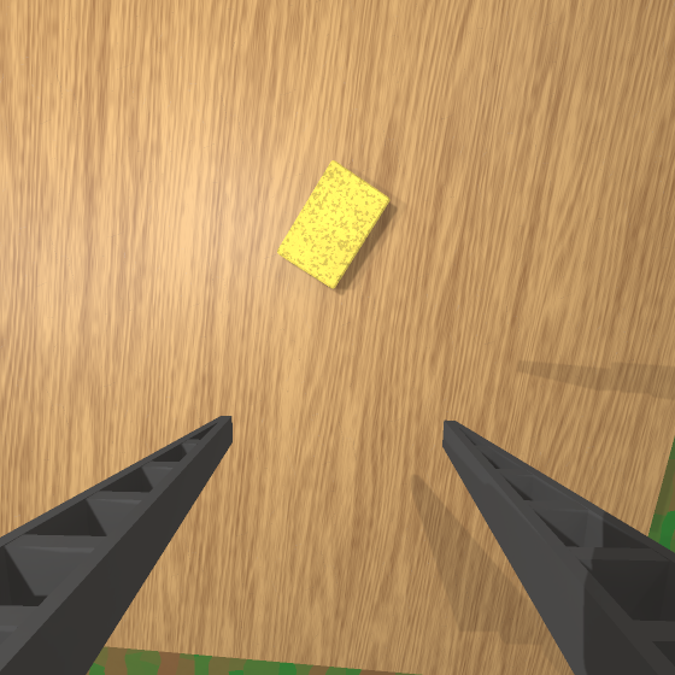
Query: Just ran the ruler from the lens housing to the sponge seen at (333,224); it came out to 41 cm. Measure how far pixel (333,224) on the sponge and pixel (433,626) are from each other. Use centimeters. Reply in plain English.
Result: Measured in 3D, the distance from pixel (333,224) on the sponge to pixel (433,626) is 57.8 cm.
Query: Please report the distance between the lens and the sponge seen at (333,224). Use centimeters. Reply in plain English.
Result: The camera is separated from the sponge seen at (333,224) by 41 cm.
